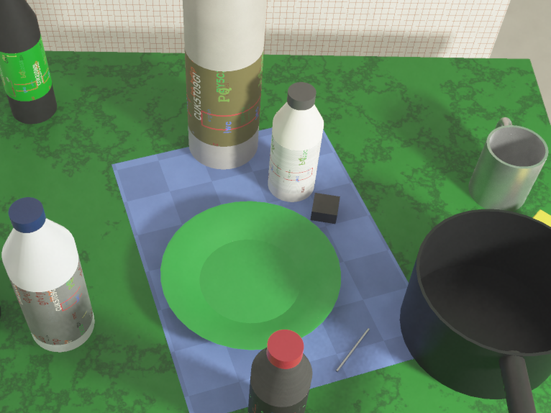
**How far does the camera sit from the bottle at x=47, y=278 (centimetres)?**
The depth is 68.5 cm.

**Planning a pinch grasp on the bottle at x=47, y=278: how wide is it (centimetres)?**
Around 6.6 cm, I'd say.

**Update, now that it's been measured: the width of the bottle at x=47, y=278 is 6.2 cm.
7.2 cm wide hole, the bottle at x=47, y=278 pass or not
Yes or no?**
Yes

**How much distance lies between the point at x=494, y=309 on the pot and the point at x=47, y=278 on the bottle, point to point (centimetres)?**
I get 44.3 cm.

